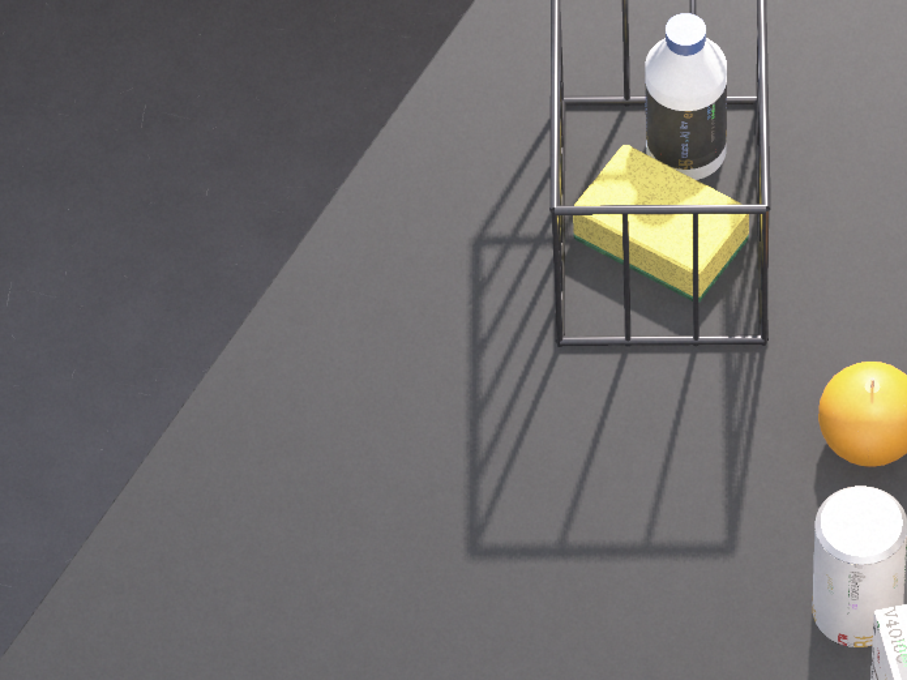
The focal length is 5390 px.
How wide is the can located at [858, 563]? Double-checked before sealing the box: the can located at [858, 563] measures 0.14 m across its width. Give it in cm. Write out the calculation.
Real span = 14.0 cm (your figure)
There's nothing to calculate: the width is 14.0 cm.
